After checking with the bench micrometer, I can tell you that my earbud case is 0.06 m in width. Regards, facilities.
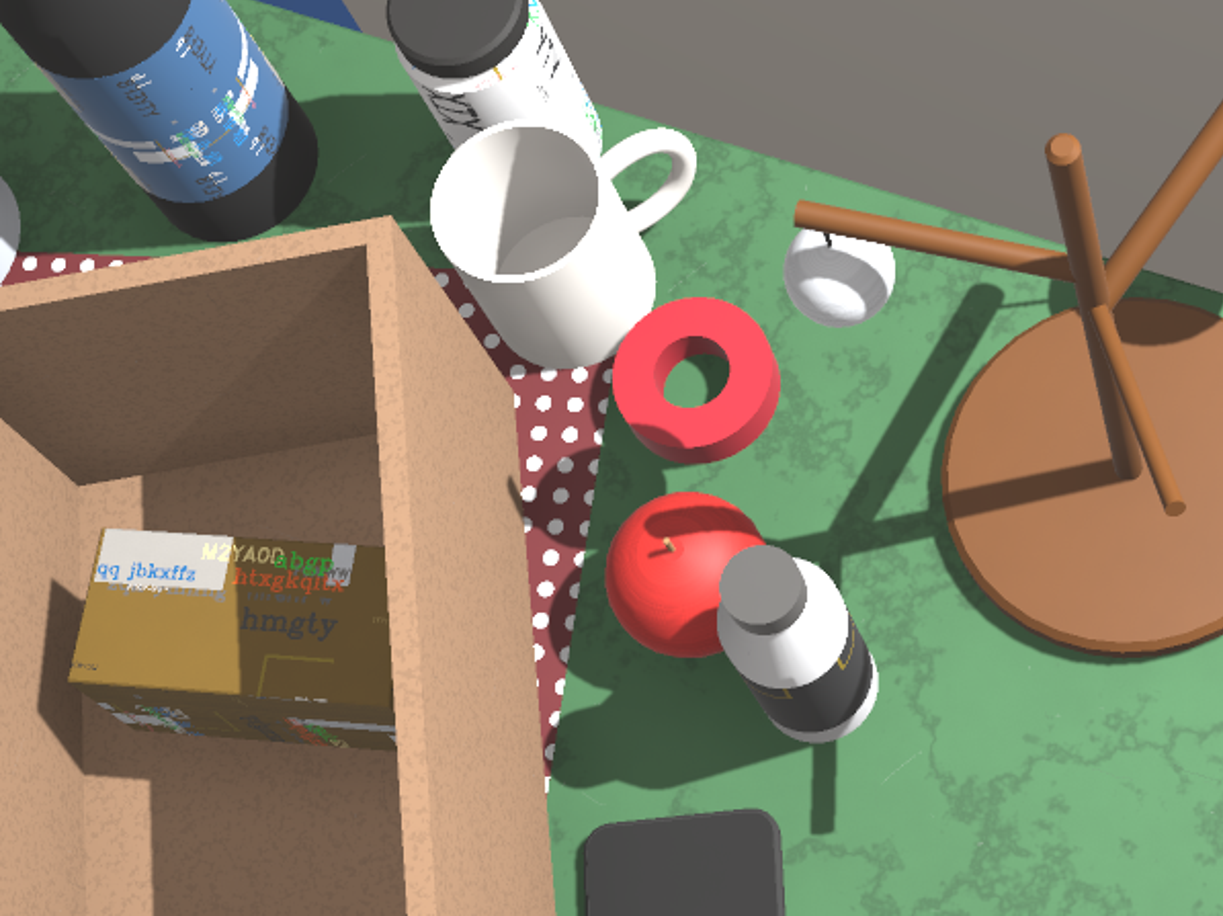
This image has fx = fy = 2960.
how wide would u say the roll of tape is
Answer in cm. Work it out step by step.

Depth ≈ 121.0 cm
Endpoints: (625, 416), (768, 344)
Apparent size = √((768 − 625)² + (416 − 344)²) = 160 px
Actual size = depth × apparent size ÷ focal length = 121.0 × 160 ÷ 2960 = 6.5 cm
